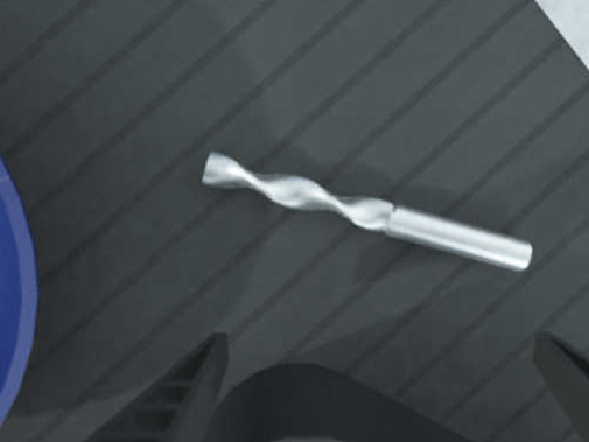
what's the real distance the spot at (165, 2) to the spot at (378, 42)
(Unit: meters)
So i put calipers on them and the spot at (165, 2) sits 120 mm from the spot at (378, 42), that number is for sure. 0.12
